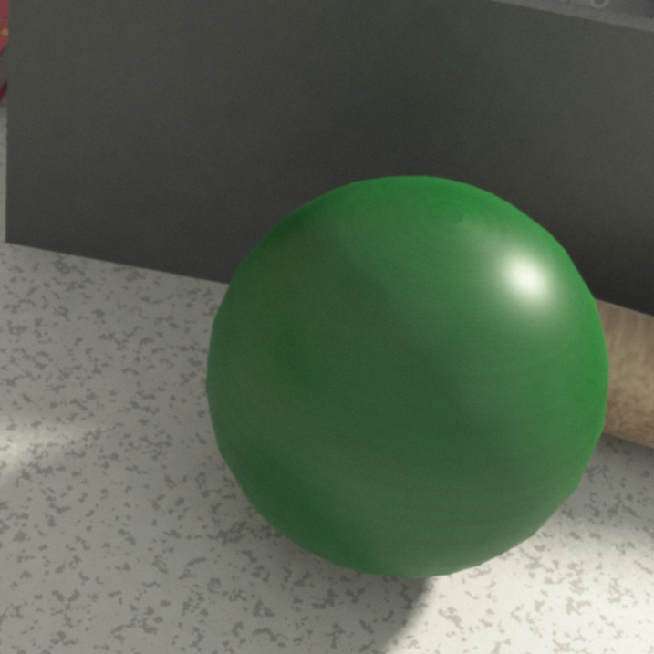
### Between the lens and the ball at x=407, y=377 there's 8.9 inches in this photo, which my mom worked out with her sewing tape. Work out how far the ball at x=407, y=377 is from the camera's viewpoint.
8.9 inches.

